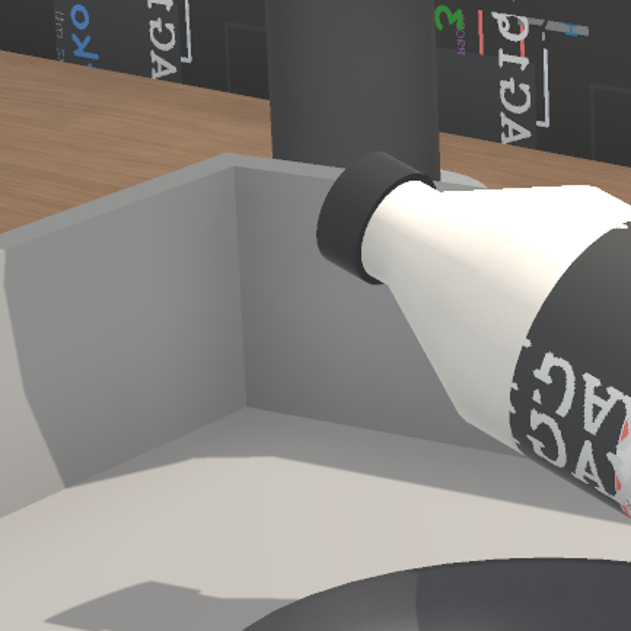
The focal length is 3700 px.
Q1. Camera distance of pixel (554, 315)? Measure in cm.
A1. 83.8 cm, roughly.

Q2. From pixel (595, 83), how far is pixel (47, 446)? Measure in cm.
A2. It's about 39.4 cm.

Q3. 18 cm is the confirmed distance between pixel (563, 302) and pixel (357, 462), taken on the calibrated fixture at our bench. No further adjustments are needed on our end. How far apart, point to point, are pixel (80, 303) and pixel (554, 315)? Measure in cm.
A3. It comes to 19.1 cm.

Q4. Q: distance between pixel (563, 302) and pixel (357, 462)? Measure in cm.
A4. It's 18 cm, as stated.

